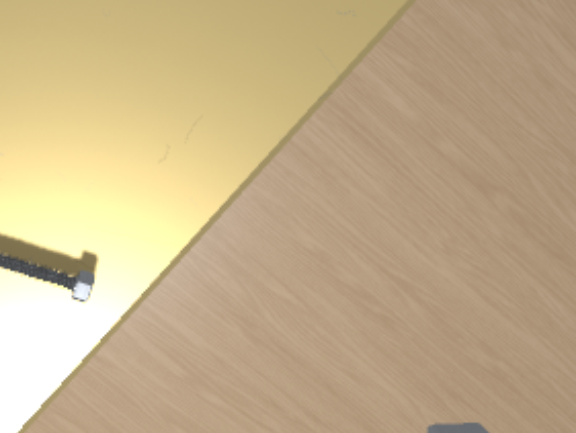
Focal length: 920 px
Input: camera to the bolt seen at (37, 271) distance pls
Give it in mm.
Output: 196 millimetres
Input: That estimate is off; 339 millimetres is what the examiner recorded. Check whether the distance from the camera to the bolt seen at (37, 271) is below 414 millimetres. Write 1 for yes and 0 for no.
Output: 1
